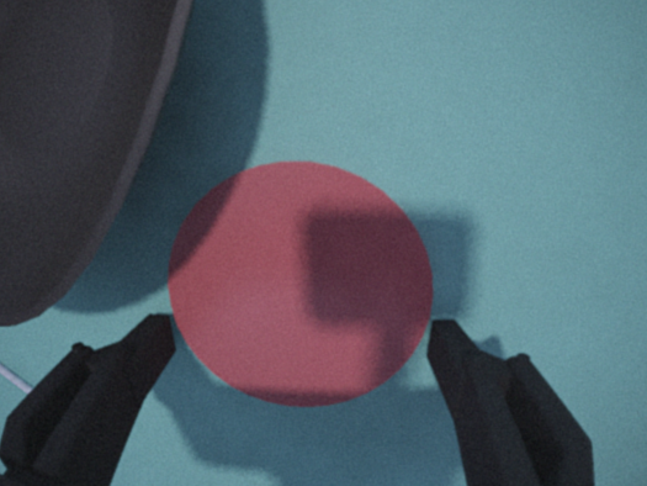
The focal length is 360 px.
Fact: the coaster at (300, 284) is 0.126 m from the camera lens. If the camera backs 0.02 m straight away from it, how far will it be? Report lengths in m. 0.146
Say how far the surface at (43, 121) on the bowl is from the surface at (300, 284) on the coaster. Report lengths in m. 0.128
